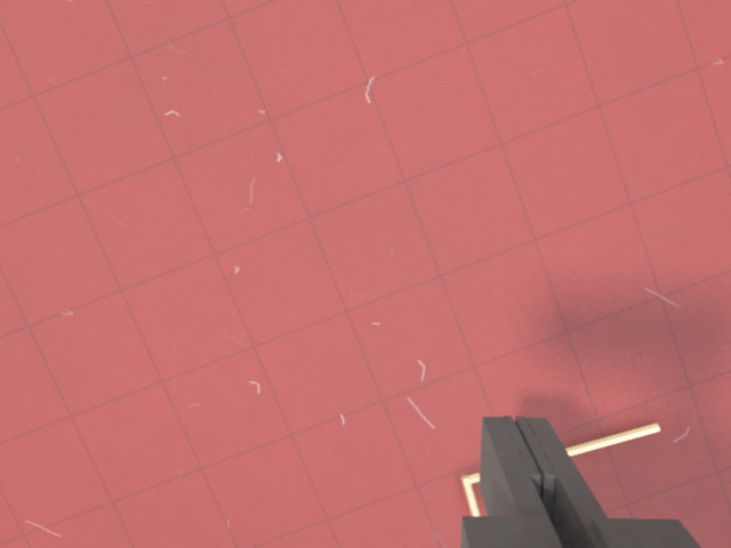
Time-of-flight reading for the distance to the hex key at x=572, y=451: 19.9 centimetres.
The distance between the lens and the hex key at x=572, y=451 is 19.9 centimetres.
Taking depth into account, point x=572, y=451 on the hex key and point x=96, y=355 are 14.3 centimetres apart.
